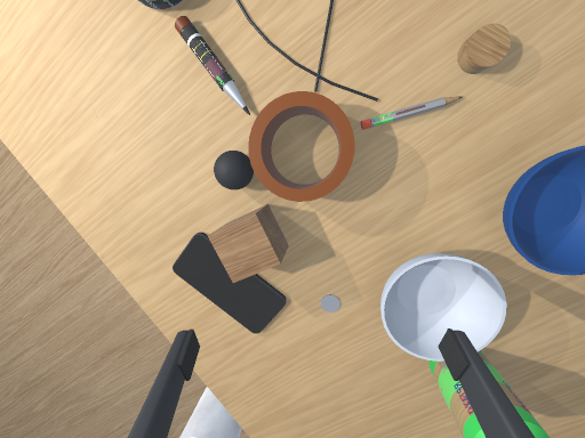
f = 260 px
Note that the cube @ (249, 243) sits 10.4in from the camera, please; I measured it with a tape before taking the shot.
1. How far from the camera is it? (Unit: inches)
10.4
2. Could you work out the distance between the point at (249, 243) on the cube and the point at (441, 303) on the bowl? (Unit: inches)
9.2
